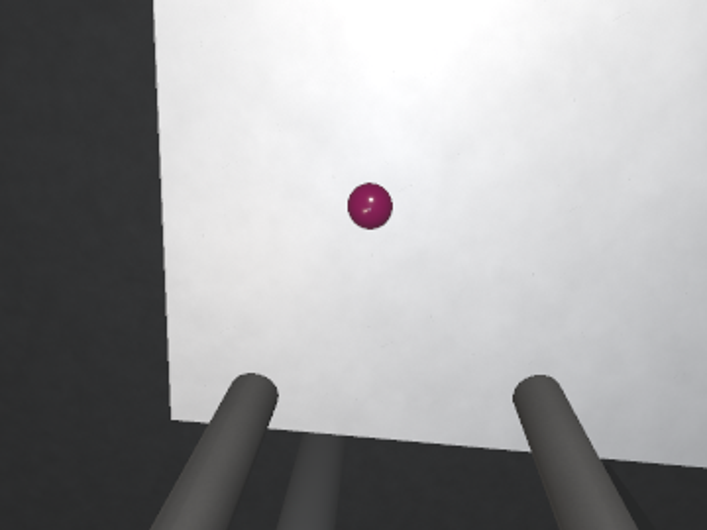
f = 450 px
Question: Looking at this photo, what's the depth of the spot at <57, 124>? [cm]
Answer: 134.1 cm

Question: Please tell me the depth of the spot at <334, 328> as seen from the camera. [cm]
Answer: 48.8 cm

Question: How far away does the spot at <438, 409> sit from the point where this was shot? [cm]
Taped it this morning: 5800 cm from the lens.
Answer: I think there's been a mix-up: it looks like 50.5 cm, not 5800 cm.

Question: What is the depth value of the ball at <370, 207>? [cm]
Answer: 41.1 cm

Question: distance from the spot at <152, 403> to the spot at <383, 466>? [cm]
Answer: 81.8 cm

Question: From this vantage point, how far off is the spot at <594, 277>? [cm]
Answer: 45.5 cm

